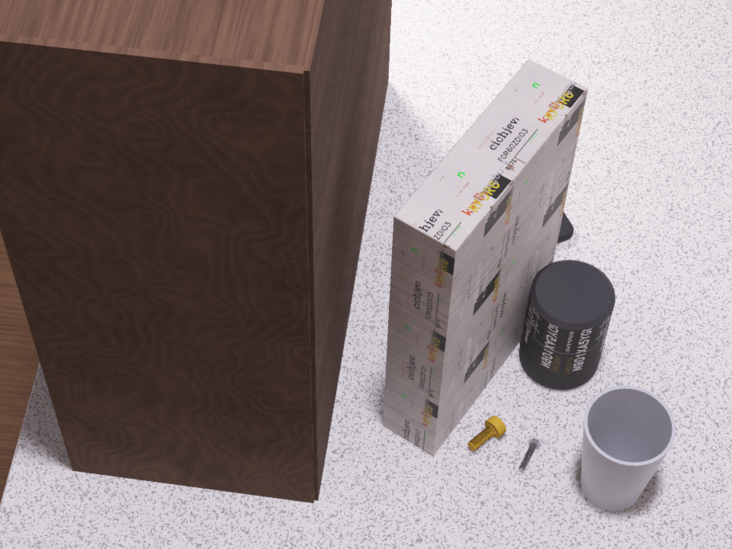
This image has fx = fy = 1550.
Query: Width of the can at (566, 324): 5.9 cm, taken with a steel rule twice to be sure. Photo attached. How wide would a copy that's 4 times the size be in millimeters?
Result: 236 millimetres.
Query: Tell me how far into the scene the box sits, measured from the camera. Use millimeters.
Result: 963 millimetres.
